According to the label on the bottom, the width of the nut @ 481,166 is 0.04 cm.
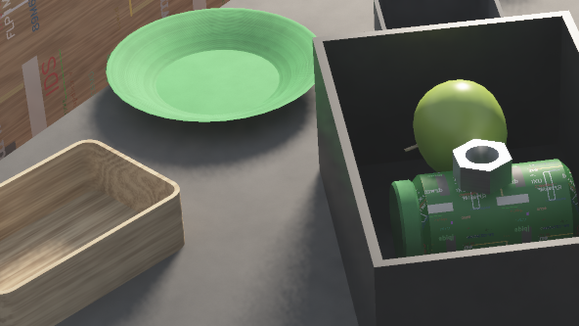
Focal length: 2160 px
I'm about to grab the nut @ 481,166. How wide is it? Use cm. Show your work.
0.04 cm can't be right, so I'll go by the picture.
Distance from the camera ≈ 155.0 cm
Endpoints: (453, 166), (511, 166)
Apparent size = 511 − 453 = 58 px
Physical size = distance from the camera × apparent size / focal length = 155.0 × 58 / 2160 = 4.2 cm
